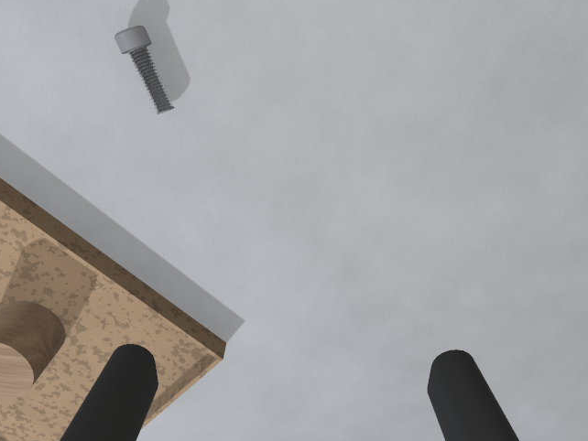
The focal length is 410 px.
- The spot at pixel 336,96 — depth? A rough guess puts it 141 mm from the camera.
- 176 mm
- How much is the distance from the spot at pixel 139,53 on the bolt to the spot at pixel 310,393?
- 201 mm
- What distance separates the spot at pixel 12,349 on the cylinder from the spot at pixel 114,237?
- 66 mm
